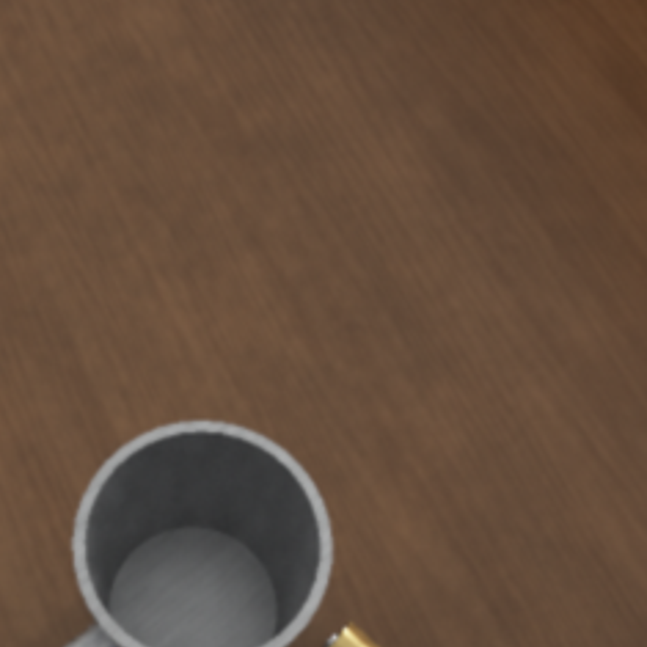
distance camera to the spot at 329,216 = 0.41m.
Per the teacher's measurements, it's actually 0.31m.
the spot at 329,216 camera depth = 0.31m.
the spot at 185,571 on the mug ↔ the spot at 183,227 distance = 0.12m.
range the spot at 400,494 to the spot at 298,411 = 0.04m.
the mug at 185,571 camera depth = 0.24m.
